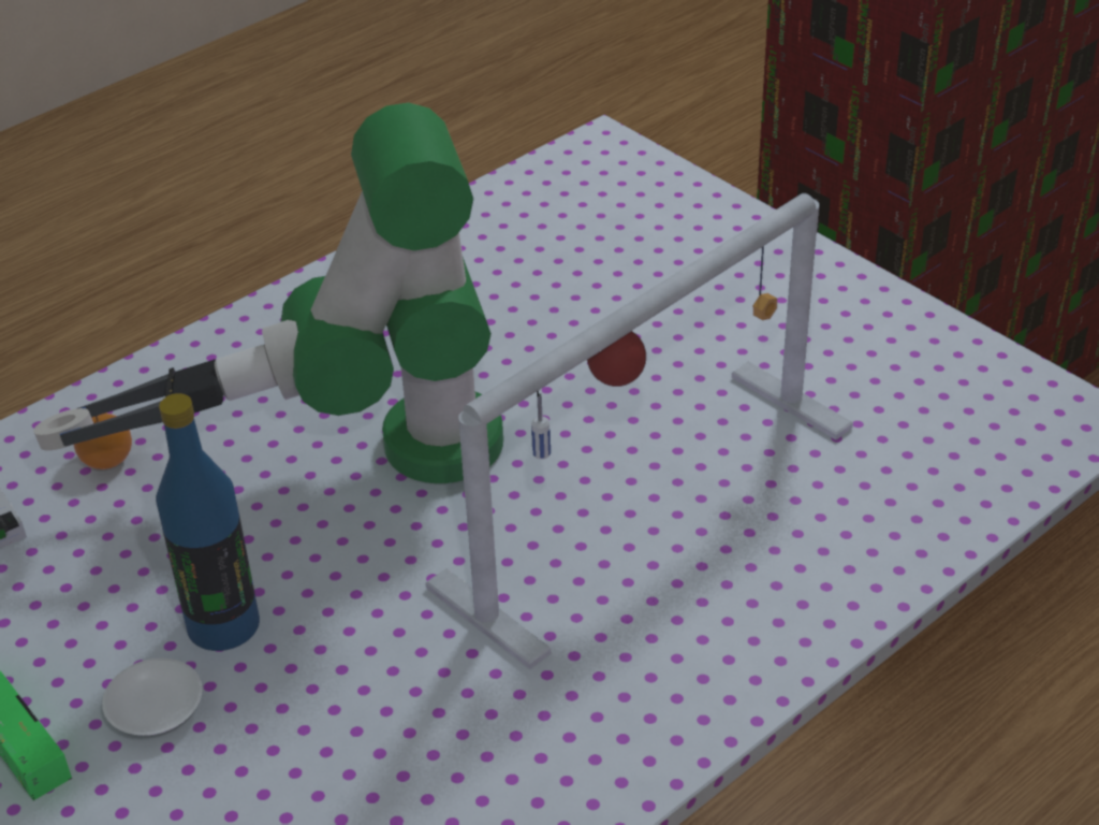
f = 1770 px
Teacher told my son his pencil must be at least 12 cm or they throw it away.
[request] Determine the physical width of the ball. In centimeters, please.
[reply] 6
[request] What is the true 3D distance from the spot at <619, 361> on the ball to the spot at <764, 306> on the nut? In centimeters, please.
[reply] 24
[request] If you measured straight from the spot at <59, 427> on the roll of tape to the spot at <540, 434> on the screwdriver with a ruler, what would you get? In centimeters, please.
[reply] 53
